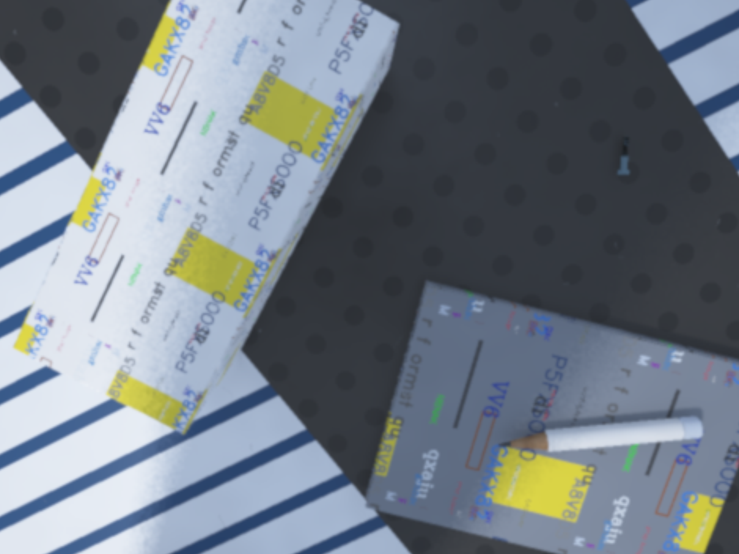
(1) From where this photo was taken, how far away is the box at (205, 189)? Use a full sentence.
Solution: The z-distance from the camera to the box at (205, 189) is 20.5 cm.
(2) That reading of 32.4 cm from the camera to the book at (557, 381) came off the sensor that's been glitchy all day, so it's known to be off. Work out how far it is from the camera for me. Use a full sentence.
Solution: The book at (557, 381) is at a depth of 30.4 cm.
